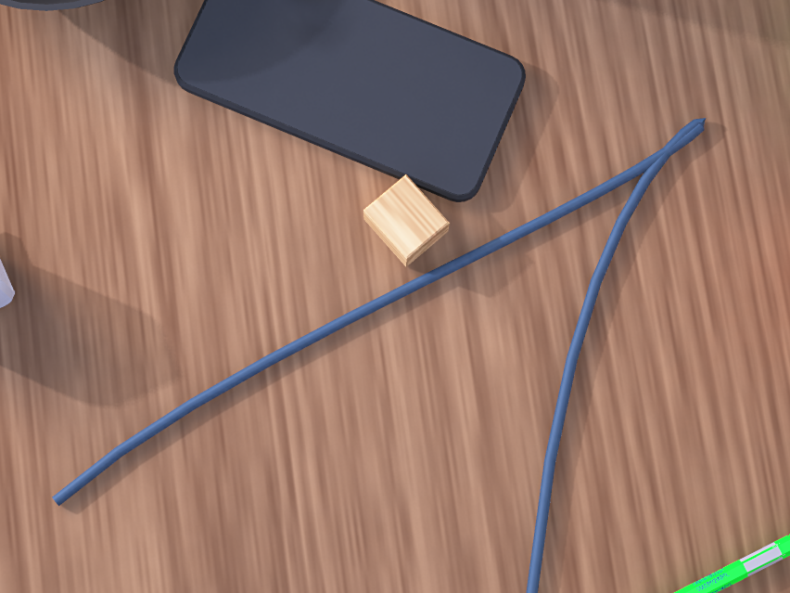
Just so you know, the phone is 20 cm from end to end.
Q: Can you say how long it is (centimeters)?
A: 20
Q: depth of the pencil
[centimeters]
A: 101.1
